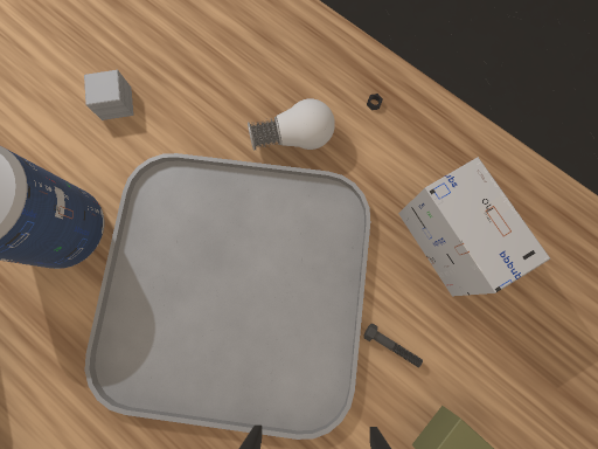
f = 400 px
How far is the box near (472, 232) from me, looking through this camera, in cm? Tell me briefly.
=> The camera is 27.1 centimeters from the box near (472, 232).
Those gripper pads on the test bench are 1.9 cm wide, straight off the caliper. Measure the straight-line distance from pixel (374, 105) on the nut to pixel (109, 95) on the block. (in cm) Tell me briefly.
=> Estimated: 23.8 centimeters.
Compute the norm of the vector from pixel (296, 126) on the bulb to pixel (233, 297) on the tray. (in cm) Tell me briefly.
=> About 15.4 centimeters, straight-line.
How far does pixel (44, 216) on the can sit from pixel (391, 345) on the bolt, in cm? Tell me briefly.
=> Around 27.6 centimeters.
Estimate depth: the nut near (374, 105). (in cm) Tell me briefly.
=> I'd say 37.1 centimeters.
